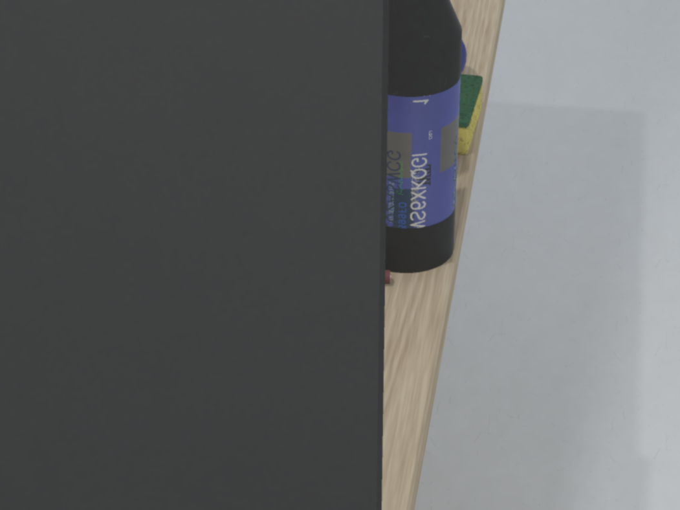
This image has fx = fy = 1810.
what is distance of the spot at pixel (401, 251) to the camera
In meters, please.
1.37

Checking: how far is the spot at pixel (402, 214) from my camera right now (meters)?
1.35

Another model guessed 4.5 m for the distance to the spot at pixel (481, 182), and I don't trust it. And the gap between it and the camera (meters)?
2.71

